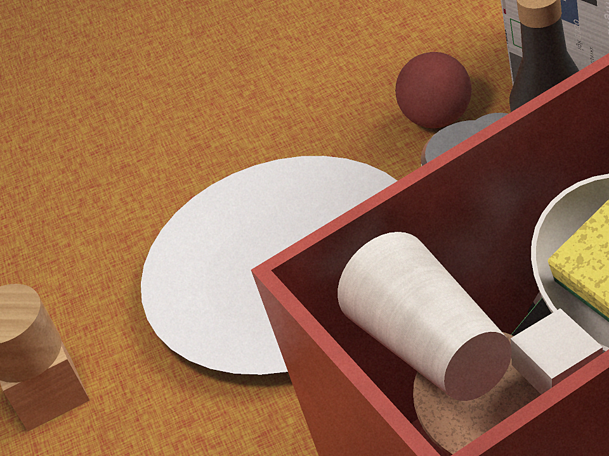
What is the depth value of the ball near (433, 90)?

45.4 inches

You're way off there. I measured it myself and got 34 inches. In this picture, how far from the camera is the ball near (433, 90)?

34 inches

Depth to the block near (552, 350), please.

22.9 inches

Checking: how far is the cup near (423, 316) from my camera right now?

22.5 inches

